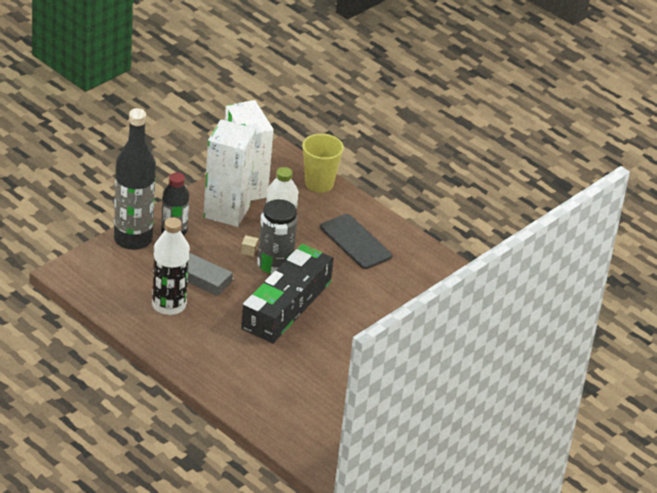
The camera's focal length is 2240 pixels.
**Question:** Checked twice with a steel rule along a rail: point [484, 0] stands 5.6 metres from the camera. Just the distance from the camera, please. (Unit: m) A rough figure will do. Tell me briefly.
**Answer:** The answer is 5.6 metres.

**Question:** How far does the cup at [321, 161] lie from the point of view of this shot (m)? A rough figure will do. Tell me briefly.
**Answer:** That's 3.7 metres.

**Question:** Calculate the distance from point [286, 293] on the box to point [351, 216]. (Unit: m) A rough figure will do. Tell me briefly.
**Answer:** I get 0.3 metres.

